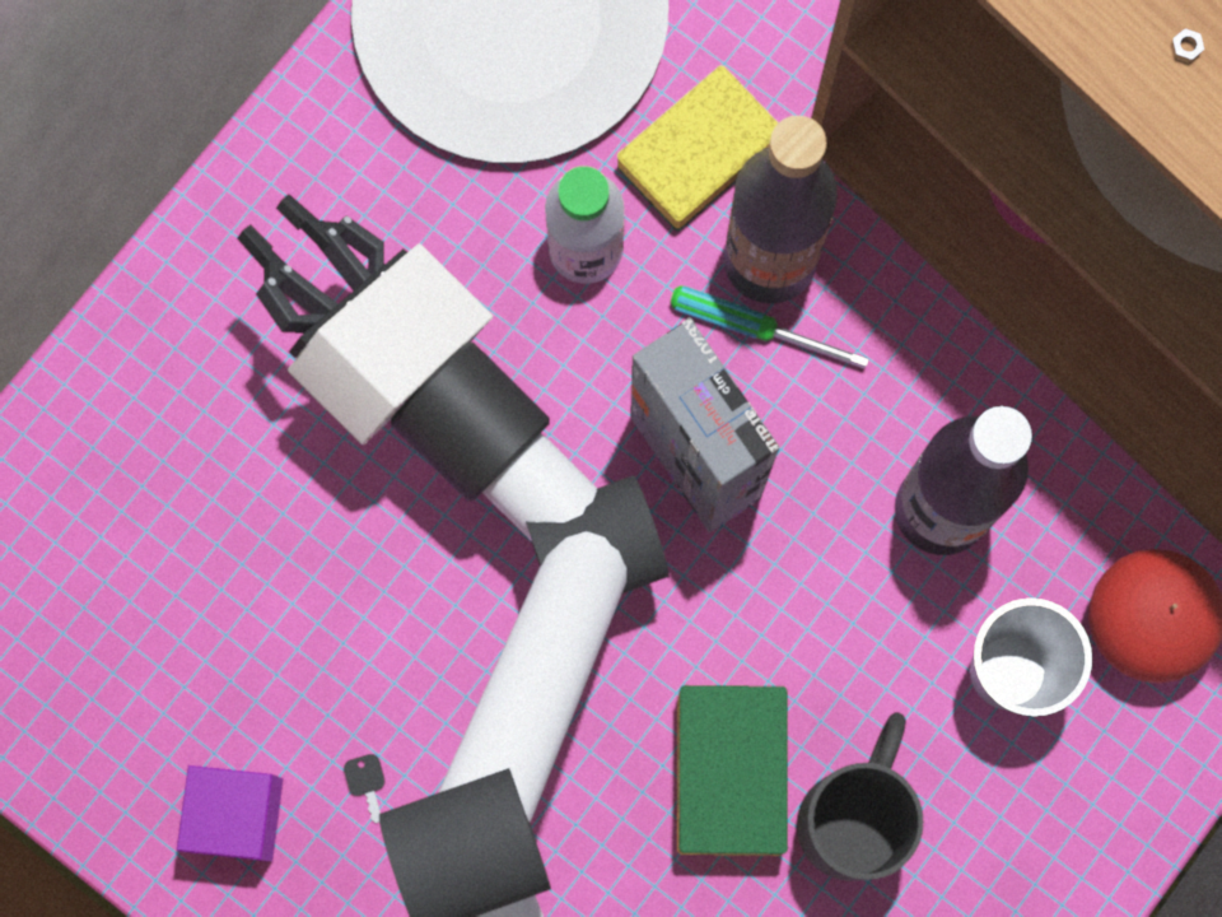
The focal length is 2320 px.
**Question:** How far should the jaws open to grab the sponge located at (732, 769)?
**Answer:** About 0.07 metres

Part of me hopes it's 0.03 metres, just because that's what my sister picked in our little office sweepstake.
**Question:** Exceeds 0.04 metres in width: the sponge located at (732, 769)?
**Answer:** Yes

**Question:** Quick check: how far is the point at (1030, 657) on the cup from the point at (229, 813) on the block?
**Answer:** About 0.5 metres

